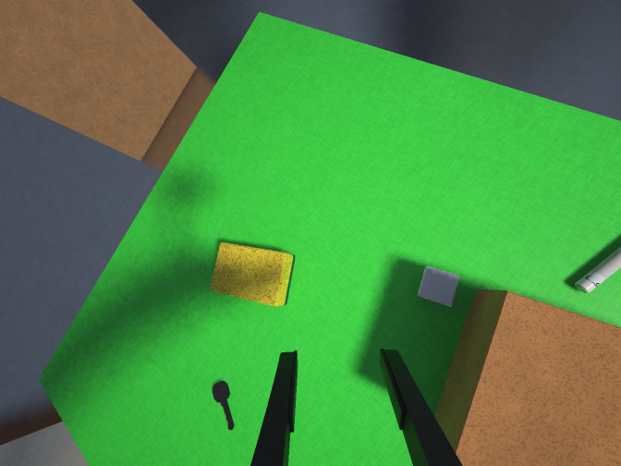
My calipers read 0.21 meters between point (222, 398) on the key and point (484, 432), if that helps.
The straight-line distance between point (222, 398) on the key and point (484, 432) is 0.21 meters.
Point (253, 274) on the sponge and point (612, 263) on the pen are 0.25 meters apart.
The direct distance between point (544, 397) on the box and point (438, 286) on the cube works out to 0.08 meters.
